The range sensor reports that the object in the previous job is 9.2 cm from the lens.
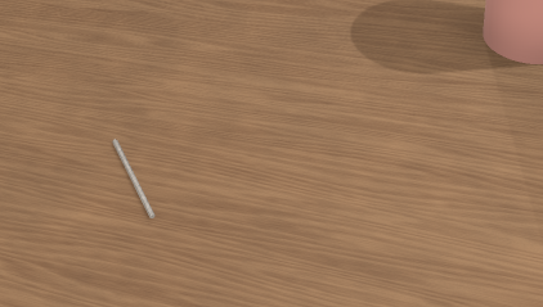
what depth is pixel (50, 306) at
Approximately 33.4 cm.

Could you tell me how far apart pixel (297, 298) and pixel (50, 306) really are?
I'd say 12.8 cm.

